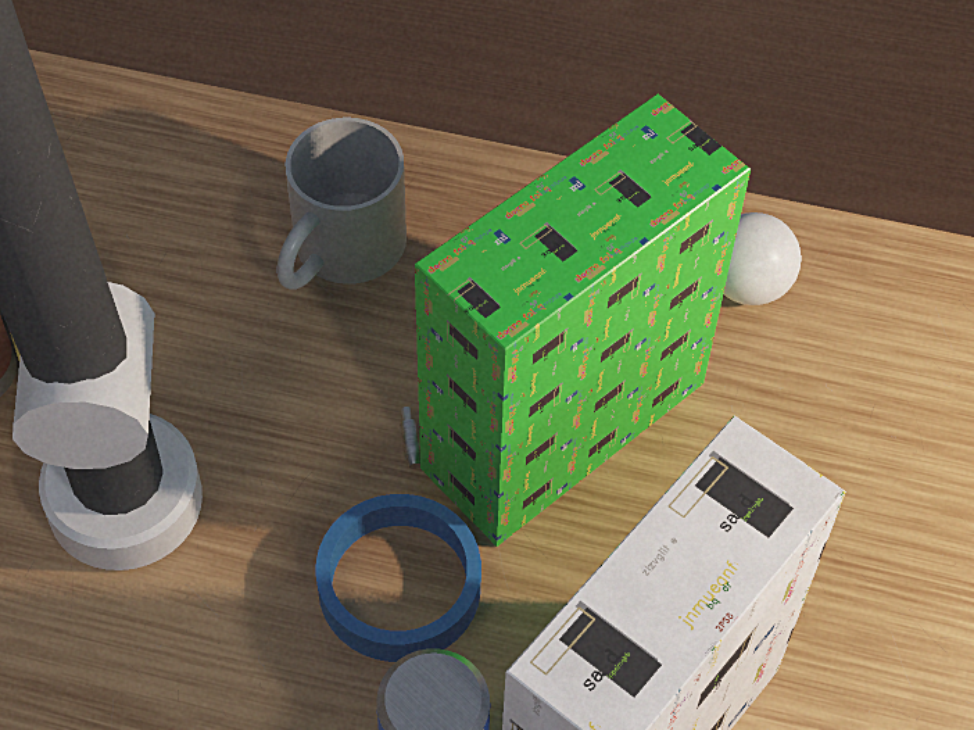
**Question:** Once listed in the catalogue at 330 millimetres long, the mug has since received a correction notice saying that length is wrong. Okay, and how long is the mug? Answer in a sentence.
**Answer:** The true length of the mug, not its pixel size, is 102 millimetres.

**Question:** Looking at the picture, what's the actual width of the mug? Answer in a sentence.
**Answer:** The true width of the mug is 69 millimetres.

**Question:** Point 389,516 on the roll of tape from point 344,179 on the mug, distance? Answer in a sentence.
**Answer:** The vector from point 389,516 on the roll of tape to point 344,179 on the mug has a length of 241 millimetres.

